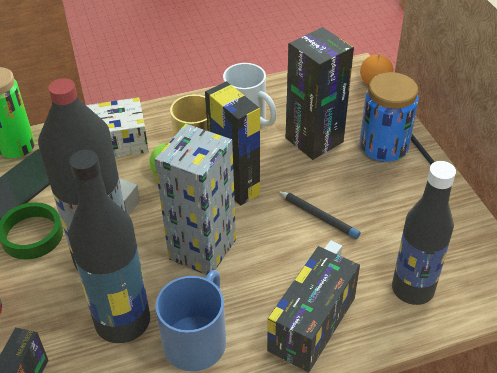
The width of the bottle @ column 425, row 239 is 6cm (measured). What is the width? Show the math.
Real size = 6.0 cm (given)
There's nothing to calculate: the width is 6.0 cm.
